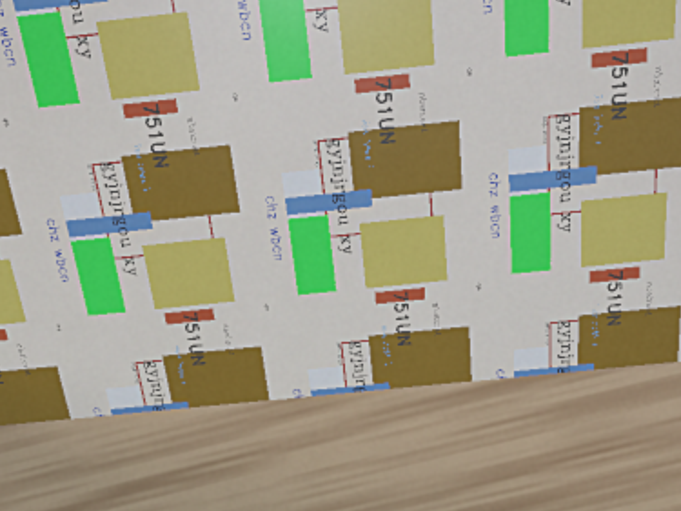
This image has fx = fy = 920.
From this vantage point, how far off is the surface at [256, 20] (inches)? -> 10.7 inches
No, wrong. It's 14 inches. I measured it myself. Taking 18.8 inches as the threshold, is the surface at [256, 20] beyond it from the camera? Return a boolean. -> false
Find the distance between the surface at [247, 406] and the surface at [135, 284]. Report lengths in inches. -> 3.1 inches
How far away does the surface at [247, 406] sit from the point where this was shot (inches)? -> 16.6 inches
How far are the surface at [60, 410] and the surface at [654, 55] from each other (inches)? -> 11.8 inches
